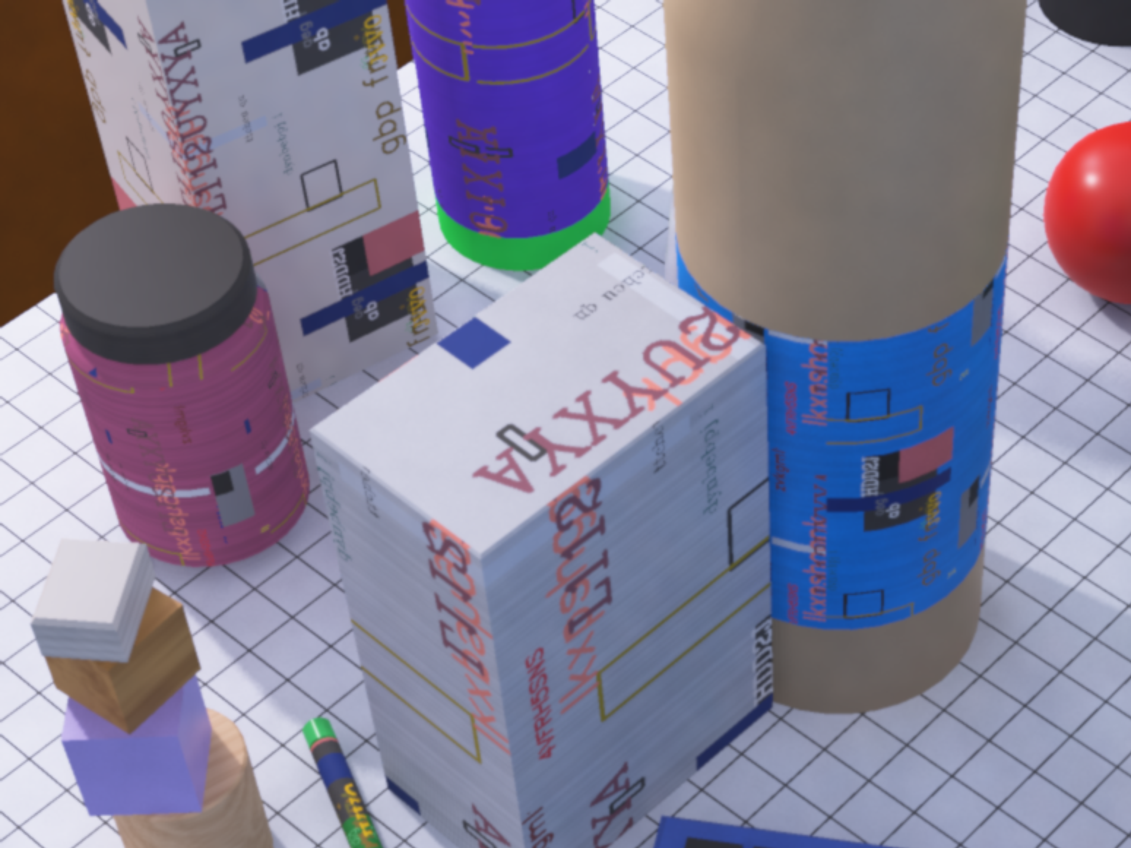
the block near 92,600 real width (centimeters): 2.5
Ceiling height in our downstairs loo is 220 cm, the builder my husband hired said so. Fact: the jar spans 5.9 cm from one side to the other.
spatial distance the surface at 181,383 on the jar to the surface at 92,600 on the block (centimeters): 11.7
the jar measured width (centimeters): 5.9
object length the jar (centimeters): 11.1
